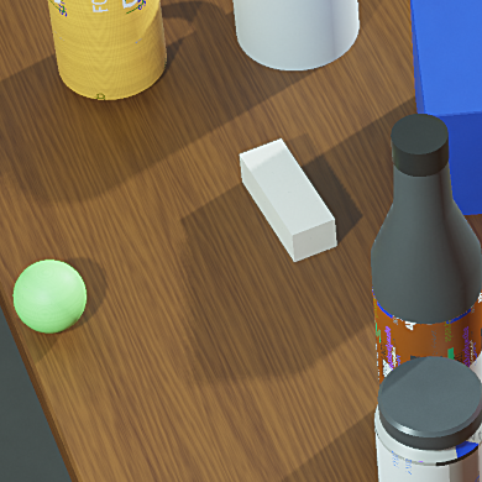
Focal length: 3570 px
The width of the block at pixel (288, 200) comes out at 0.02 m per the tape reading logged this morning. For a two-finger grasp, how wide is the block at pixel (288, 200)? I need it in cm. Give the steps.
Physical size = 2.0 cm (your figure)
So the width is 2.0 cm.
